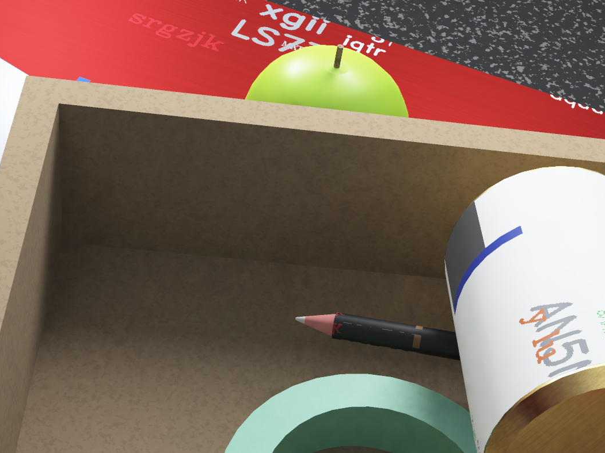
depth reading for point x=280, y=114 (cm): 41.3
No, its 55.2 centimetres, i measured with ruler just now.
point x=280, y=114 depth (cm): 55.2
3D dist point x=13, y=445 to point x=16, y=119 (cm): 15
